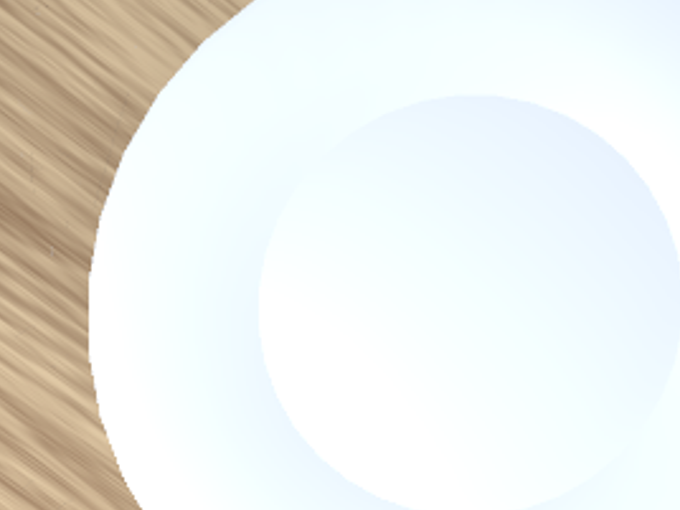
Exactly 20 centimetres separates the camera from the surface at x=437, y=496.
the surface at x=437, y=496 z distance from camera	20 centimetres
